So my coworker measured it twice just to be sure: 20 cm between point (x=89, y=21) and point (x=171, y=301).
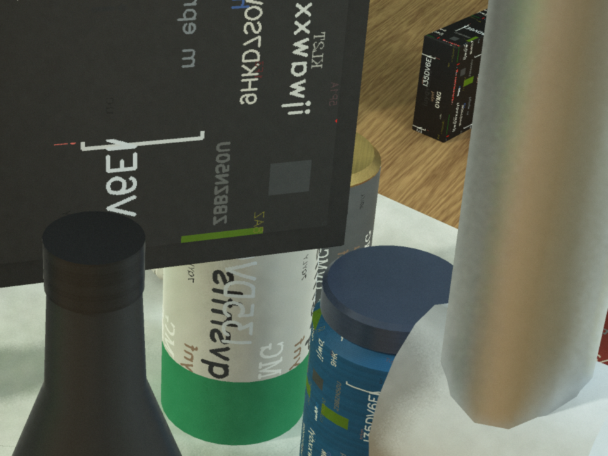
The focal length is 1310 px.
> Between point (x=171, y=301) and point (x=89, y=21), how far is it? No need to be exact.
It's 20 cm.
